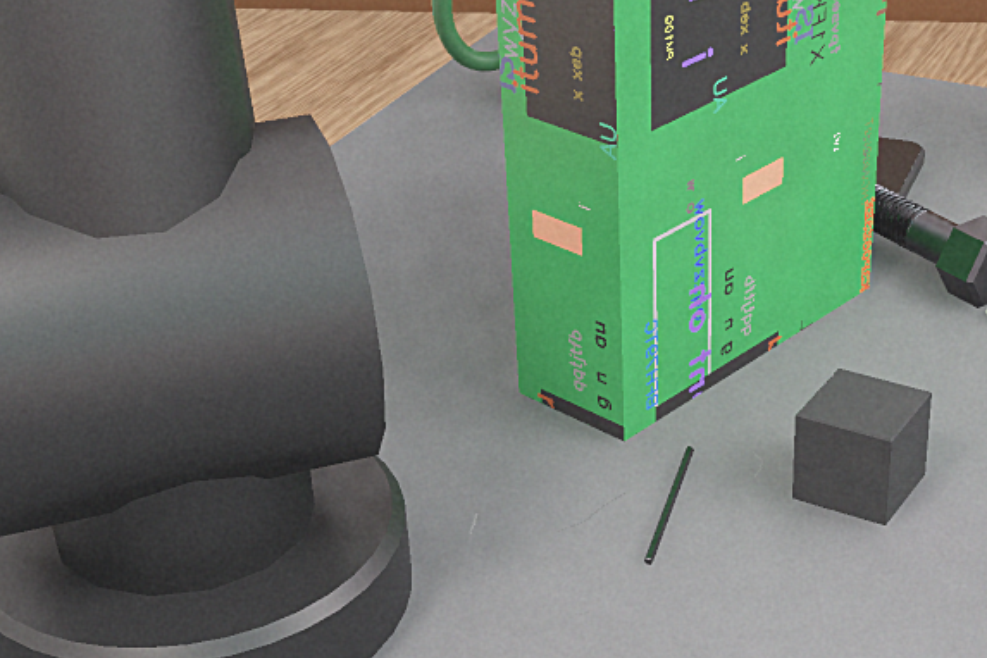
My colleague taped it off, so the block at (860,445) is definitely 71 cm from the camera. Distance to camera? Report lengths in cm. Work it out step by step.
Distance = 71.0 cm (as stated)
Answer: 71.0 cm
